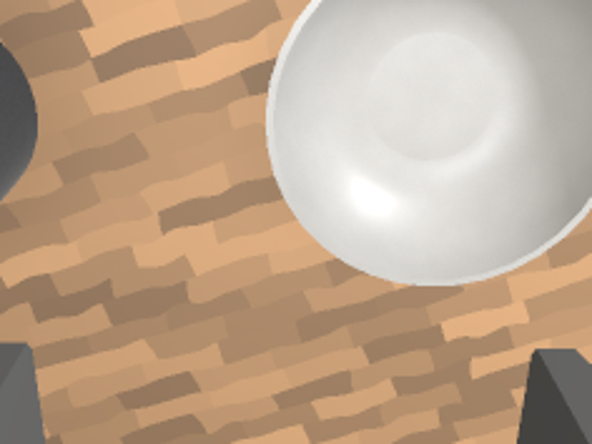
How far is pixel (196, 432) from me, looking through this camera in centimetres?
42.9 cm
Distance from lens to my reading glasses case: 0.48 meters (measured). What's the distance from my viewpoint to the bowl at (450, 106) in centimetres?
36.1 cm
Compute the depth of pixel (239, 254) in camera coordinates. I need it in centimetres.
39.1 cm
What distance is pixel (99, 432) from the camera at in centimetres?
42.8 cm
